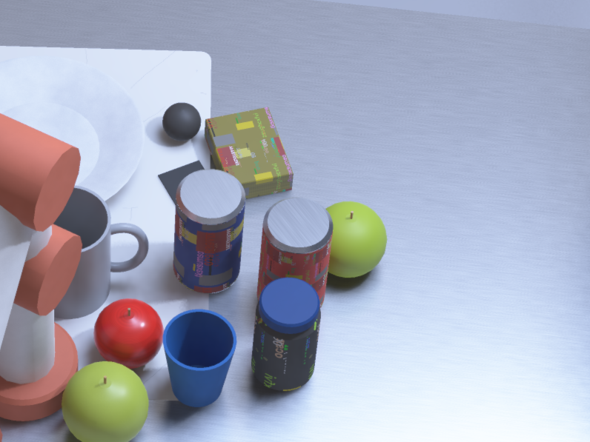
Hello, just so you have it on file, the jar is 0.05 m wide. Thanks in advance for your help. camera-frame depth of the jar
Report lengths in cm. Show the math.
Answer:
True size: about 5.0 cm (your figure)
Opposite edges: (254, 331), (318, 337)
Apparent size = sqrt((318 - 254)^2 + (337 - 331)^2) = 64 px
Focal length: about 2440 px
Depth = focal length * true size / apparent size = 2440 * 5.0 / 64 = 190.6 cm
